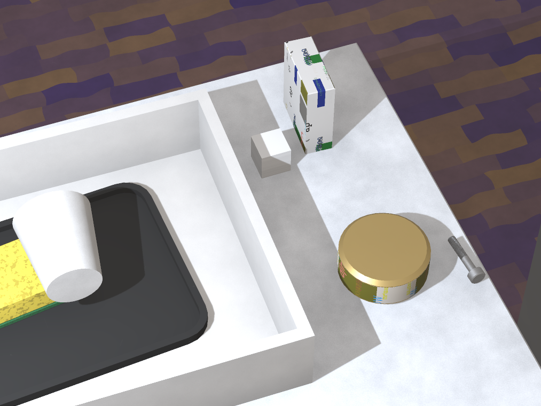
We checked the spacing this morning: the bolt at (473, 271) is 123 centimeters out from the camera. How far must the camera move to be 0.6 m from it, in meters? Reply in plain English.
Going by the figure you gave, it's 0.63 m.
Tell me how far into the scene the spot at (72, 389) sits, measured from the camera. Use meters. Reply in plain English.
The camera depth at the spot at (72, 389) is 1.17 m.
